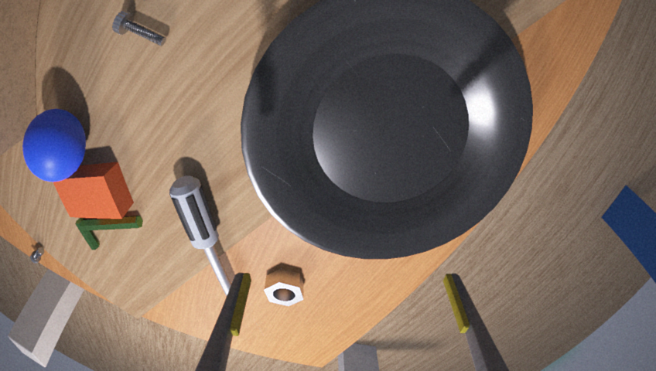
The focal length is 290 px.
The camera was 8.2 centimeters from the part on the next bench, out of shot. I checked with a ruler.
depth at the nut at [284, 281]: 19.4 centimeters
